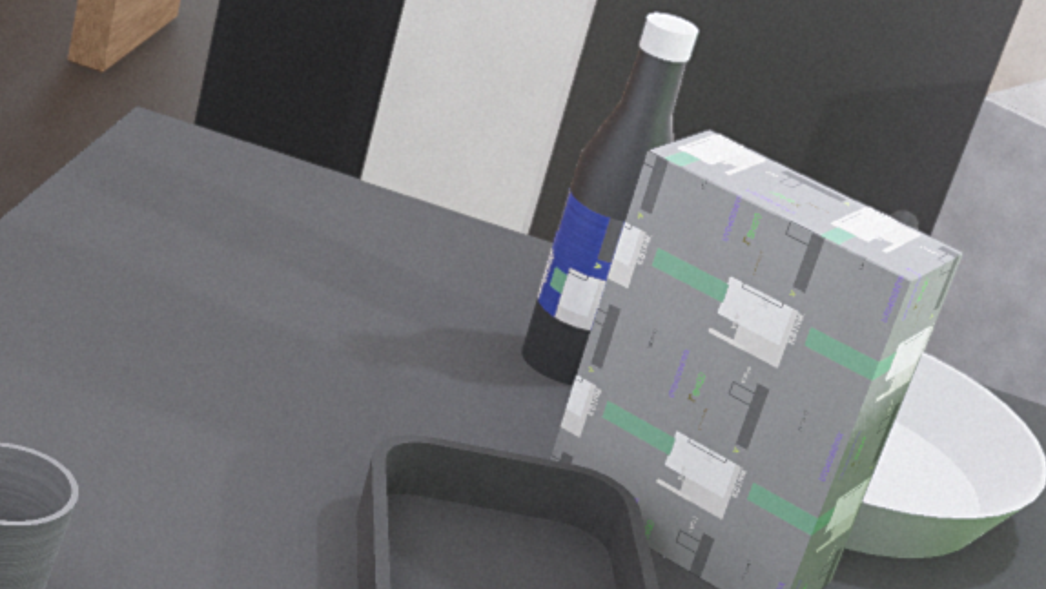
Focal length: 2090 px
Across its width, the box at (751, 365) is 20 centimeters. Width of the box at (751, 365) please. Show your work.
True size ≈ 20.0 cm (given)
No estimate is needed, so the answer is 20.0 cm.
